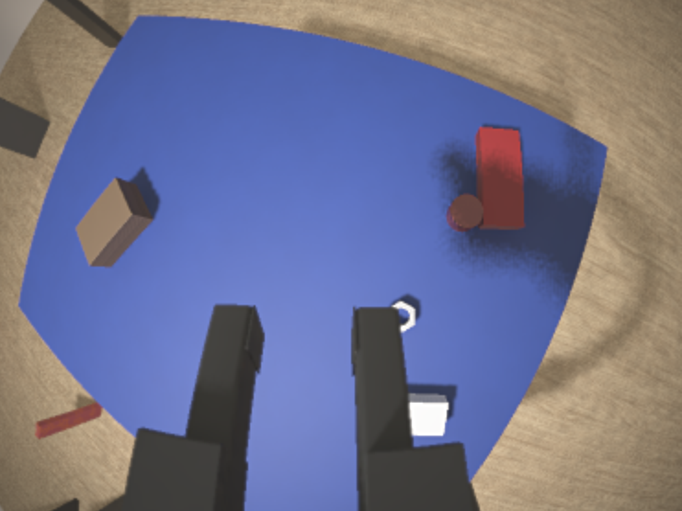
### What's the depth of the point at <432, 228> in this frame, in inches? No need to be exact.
13 in

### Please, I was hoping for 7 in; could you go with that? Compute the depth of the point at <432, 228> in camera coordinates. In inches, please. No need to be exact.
13 in

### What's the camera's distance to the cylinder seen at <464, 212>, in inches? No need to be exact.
11 in

